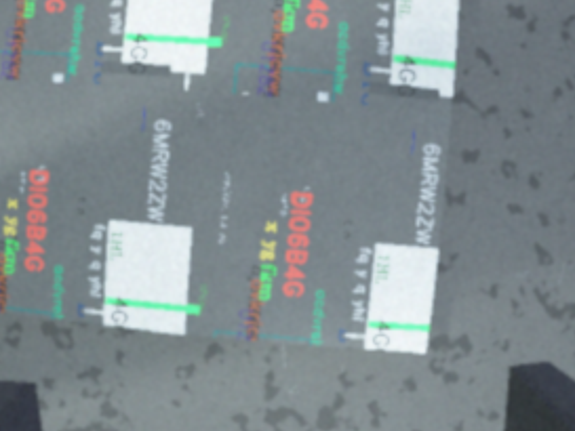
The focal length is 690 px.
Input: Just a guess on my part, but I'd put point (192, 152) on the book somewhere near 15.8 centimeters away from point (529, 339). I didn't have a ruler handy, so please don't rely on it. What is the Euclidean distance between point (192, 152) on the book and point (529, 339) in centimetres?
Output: About 13.5 cm.
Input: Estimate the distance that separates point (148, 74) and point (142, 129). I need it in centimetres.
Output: About 1.8 cm.
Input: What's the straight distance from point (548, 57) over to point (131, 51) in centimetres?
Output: About 14.3 cm.
